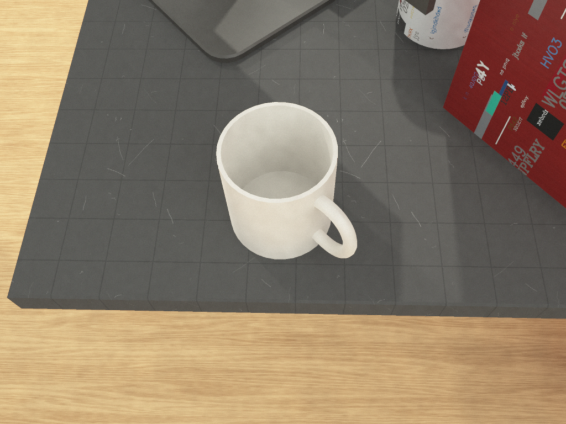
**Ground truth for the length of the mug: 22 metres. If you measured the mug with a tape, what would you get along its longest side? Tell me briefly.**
I think there's been a mix-up: it looks like 0.121 metres, not 22 metres.

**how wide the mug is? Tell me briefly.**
About 0.079 metres across.

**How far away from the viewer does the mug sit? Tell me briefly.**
The mug sits about 0.483 metres away.

